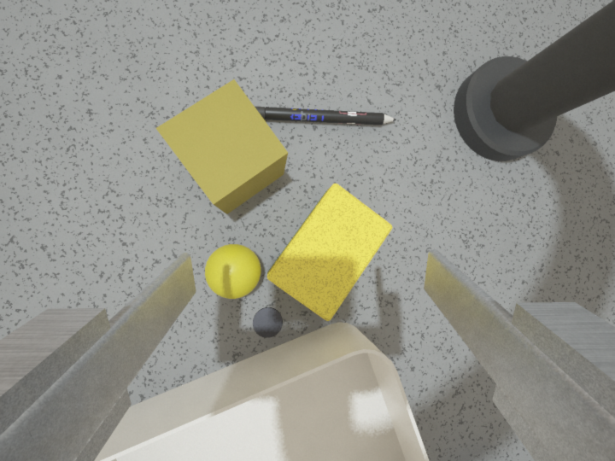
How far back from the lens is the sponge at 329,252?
21.1 cm.

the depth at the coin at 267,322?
22.8 cm.

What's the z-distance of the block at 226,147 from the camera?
17.6 cm.

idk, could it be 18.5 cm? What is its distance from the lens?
17.6 cm.

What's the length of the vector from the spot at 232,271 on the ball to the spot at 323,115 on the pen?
14.4 cm.

